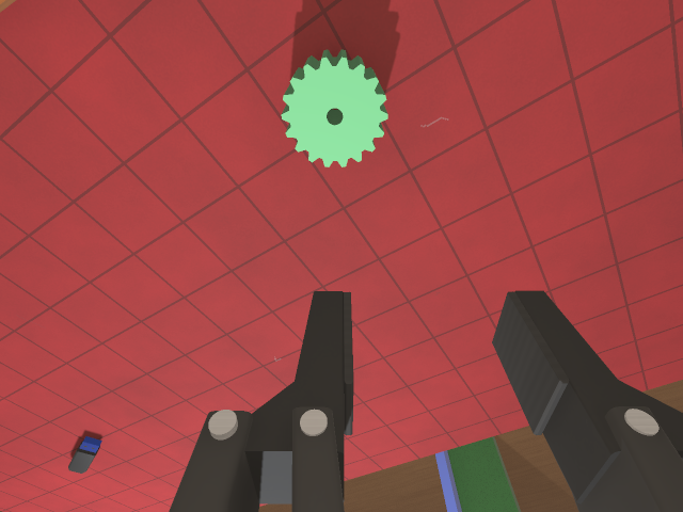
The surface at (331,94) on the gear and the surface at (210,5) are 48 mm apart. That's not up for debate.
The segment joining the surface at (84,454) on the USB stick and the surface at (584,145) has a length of 344 mm.
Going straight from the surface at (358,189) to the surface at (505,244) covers 73 mm.
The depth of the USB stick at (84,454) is 255 mm.
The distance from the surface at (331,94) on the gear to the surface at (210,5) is 48 mm.
